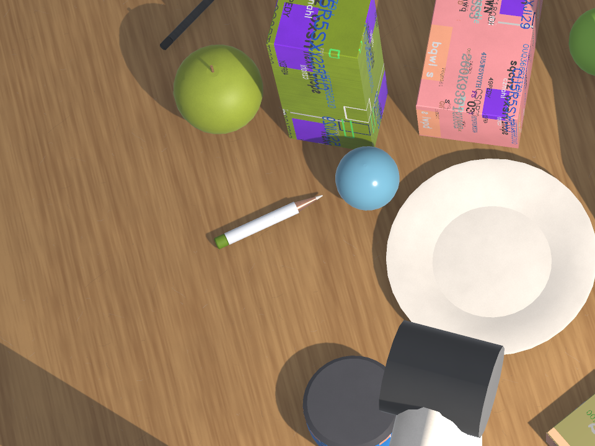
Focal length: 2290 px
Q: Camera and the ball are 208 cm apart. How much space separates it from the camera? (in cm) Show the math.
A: Depth ~ 208.0 cm (from the question)
There's nothing to calculate: the depth is 208.0 cm.
